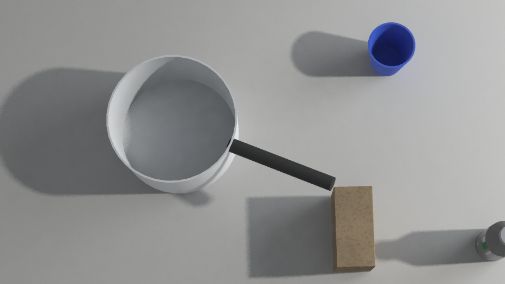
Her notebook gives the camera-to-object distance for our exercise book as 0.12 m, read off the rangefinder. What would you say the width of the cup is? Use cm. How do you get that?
Distance from the camera ≈ 150.8 cm
Edge pixels: (370, 64), (408, 29)
Size in the image = √((408 - 370)² + (64 - 29)²) = 52 px
Focal length ≈ 950 px
Real size = distance from the camera · size in the image / focal length = 150.8 · 52 / 950 = 8.3 cm
